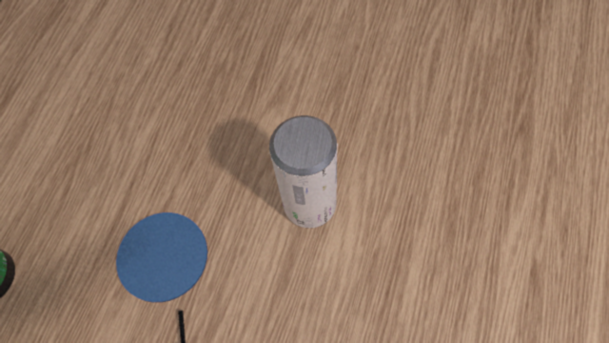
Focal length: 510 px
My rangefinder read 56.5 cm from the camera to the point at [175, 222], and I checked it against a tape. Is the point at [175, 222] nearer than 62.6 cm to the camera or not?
Yes

